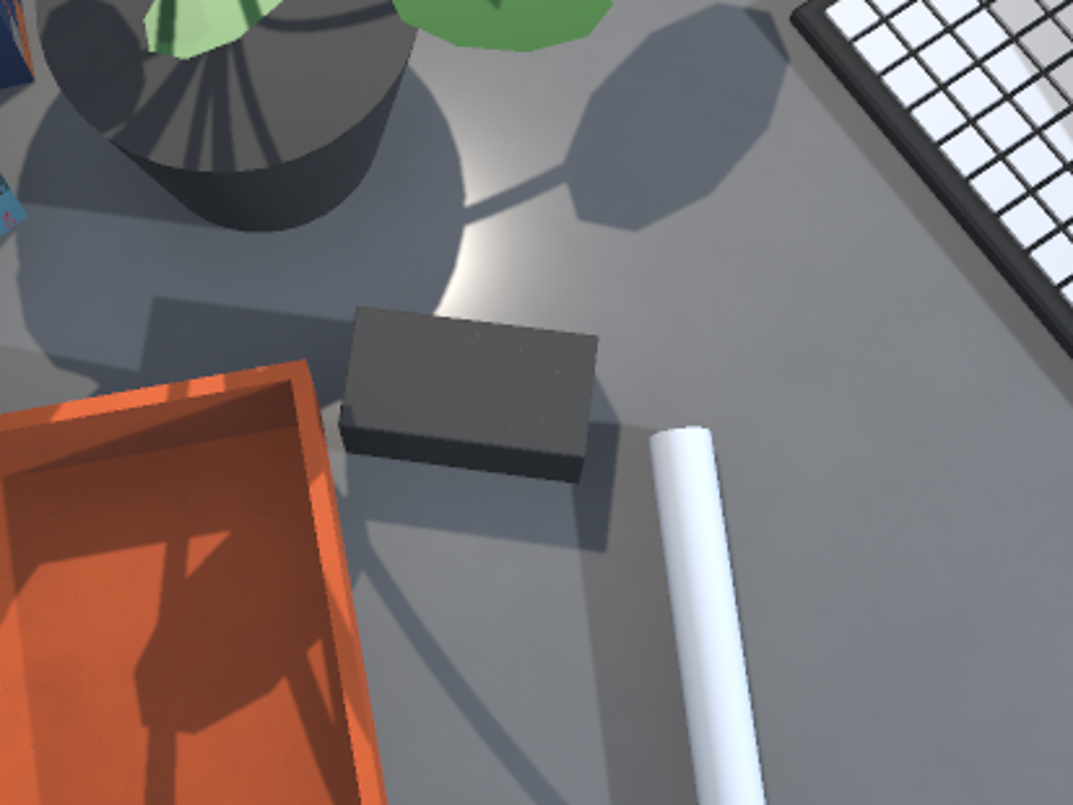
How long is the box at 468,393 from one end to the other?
9.5cm
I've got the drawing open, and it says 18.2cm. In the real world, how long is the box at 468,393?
18.2cm
